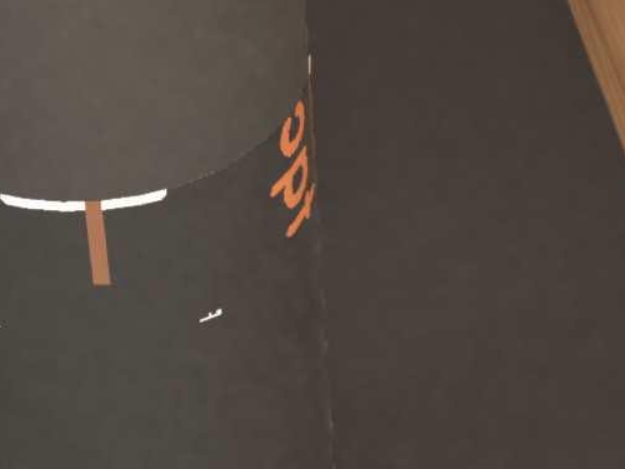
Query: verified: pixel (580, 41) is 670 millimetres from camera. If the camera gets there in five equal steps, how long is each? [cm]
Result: 13.4 centimeters.
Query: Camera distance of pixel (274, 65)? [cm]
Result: About 48.3 centimeters.
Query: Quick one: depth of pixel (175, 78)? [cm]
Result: About 47 centimeters.
